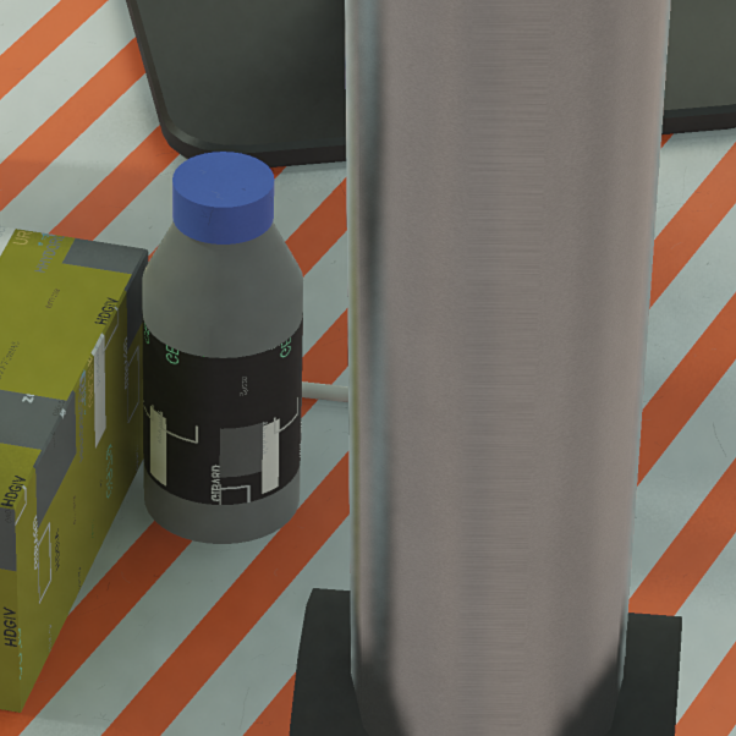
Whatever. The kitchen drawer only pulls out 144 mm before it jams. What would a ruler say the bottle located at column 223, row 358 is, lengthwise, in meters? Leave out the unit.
0.12
